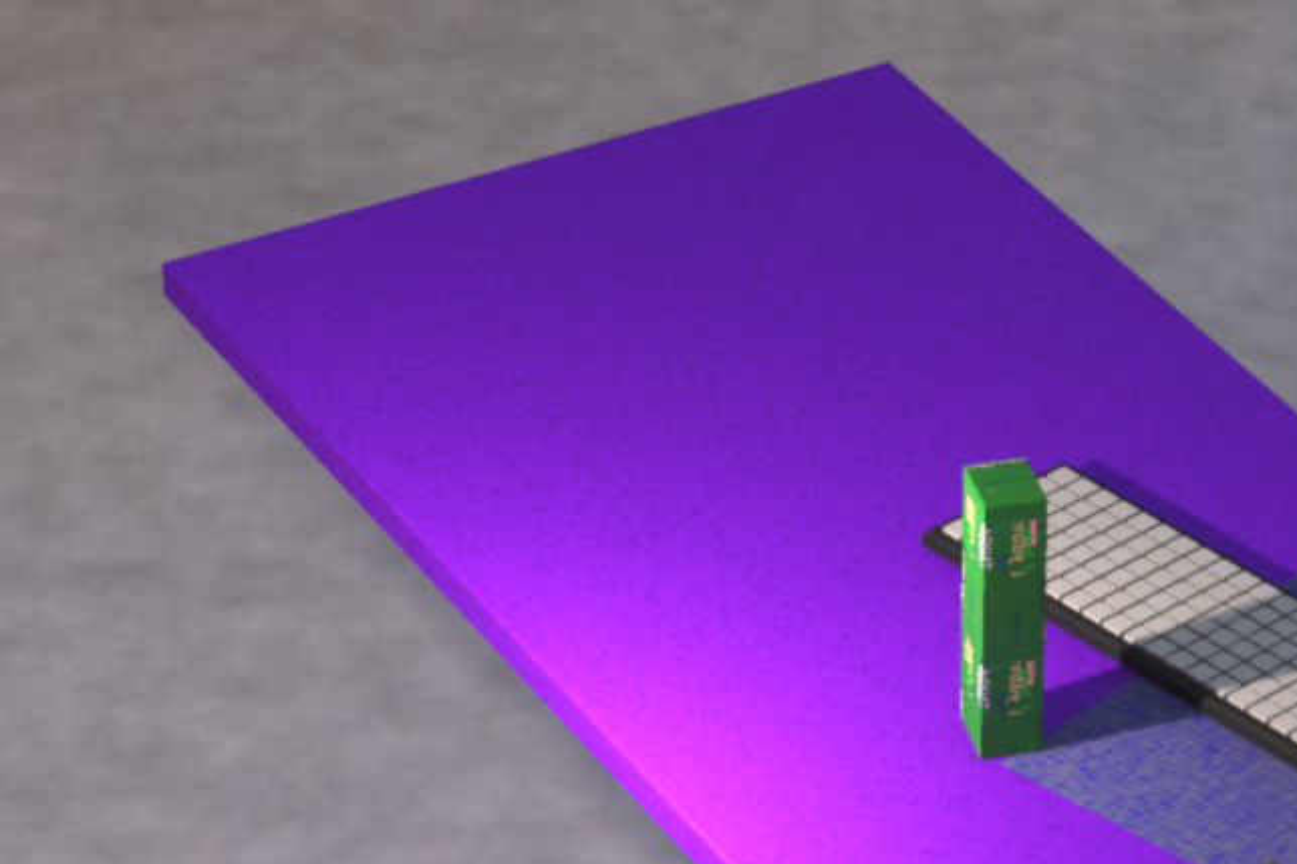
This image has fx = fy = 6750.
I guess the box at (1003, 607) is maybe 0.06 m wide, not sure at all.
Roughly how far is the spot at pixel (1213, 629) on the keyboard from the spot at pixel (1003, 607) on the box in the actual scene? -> approx. 0.21 m
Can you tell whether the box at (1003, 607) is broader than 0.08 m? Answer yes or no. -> no
